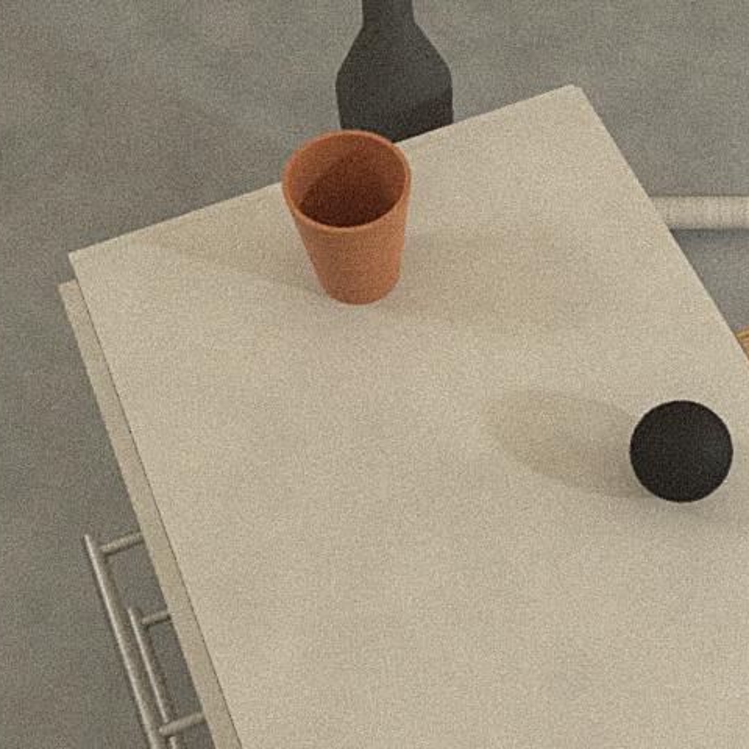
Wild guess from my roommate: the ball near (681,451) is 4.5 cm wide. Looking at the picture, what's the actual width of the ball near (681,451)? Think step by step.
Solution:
Distance from the camera ≈ 71.3 cm
Endpoints: (644, 415), (717, 487)
Size in the image = sqrt((717 - 644)^2 + (487 - 415)^2) = 103 px
Focal length ≈ 1440 px
Actual size = distance from the camera * size in the image / focal length = 71.3 * 103 / 1440 = 5.1 cm
